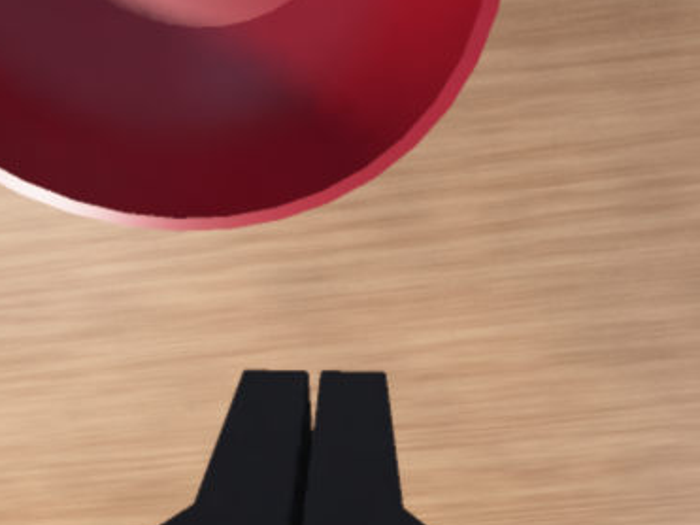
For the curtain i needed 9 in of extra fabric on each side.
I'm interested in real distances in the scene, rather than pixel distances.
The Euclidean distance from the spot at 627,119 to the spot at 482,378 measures 3 in.
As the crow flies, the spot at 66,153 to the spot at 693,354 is 7 in.
